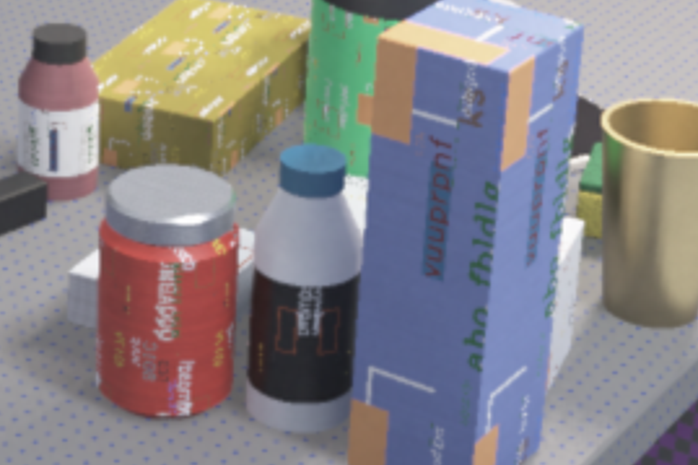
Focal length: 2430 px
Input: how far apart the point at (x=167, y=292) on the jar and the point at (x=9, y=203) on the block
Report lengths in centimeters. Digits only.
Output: 21.6
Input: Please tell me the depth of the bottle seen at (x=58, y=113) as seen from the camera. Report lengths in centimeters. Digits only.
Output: 131.8
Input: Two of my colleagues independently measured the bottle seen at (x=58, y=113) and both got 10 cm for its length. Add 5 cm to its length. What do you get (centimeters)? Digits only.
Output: 15
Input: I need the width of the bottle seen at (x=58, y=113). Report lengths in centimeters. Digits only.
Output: 4.3
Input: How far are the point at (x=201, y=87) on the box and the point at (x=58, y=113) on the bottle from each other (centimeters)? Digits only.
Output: 10.7
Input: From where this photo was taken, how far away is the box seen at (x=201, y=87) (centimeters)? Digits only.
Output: 141.6
